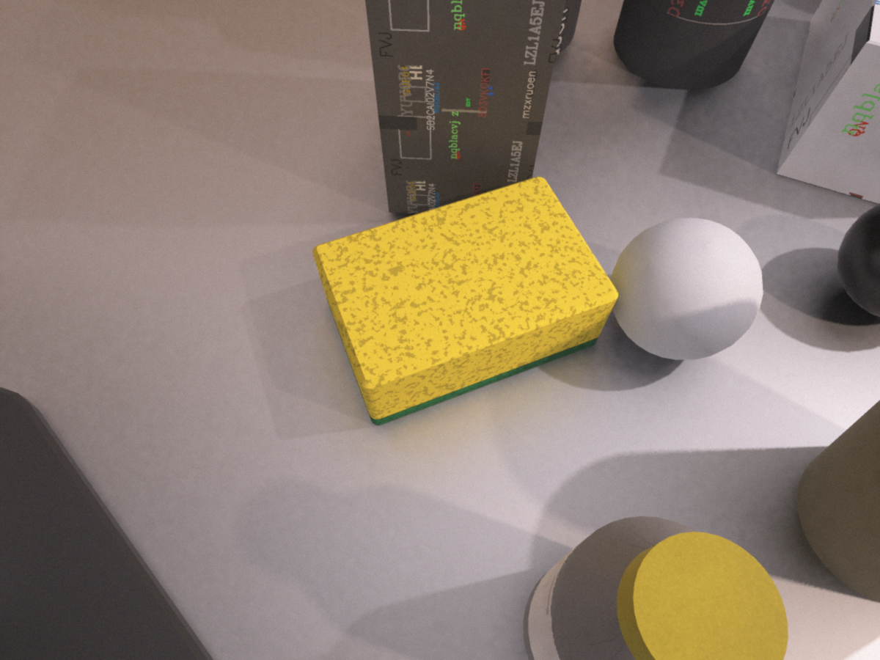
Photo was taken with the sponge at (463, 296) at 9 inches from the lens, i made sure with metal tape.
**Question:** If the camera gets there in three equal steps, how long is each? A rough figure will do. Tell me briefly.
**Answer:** That would be 3 inches.

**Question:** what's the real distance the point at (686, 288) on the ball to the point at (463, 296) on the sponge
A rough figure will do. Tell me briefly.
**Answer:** Straight line: 3 inches.

